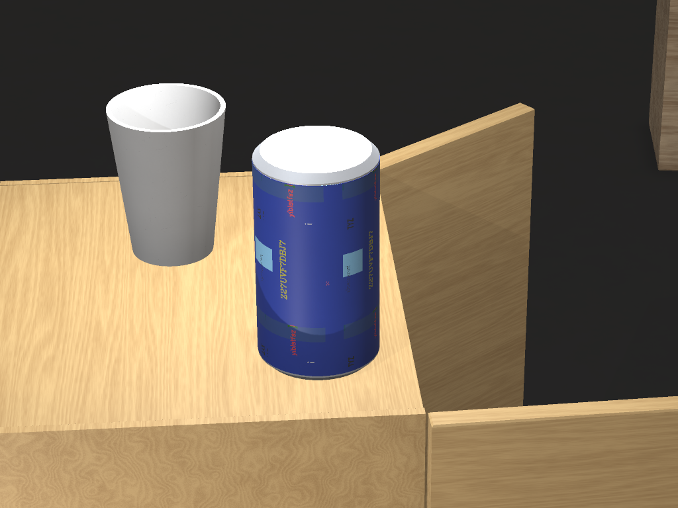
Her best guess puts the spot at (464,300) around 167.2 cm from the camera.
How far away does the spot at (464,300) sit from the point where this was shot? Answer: I'd estimate 143.7 cm.
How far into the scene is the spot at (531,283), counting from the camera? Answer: Depth: 380.9 cm.
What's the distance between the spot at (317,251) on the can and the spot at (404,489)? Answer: Roughly 13.7 cm.
